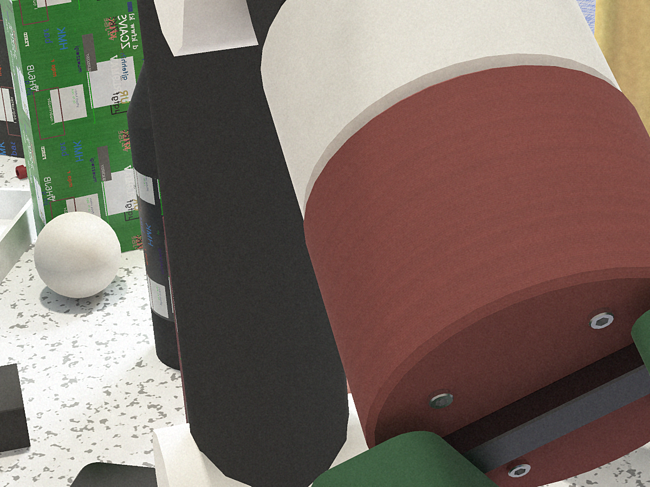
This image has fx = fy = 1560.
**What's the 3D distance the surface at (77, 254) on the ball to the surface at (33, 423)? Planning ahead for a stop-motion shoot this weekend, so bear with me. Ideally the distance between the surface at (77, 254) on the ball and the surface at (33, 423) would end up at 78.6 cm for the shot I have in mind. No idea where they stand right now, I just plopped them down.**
16.2 cm.

